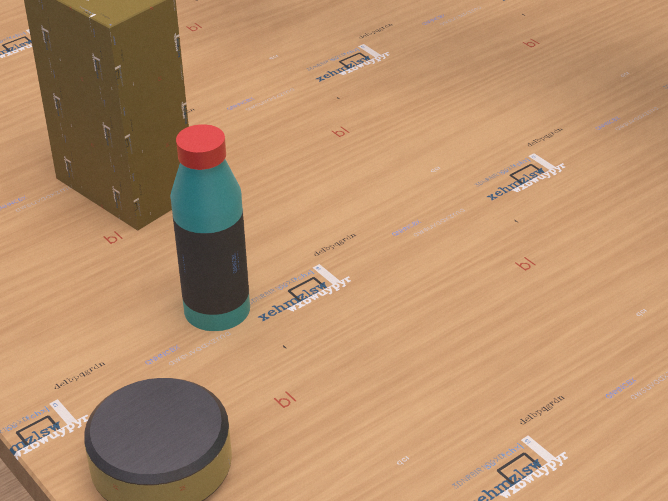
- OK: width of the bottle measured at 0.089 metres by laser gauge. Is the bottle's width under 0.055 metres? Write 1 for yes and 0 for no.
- 0
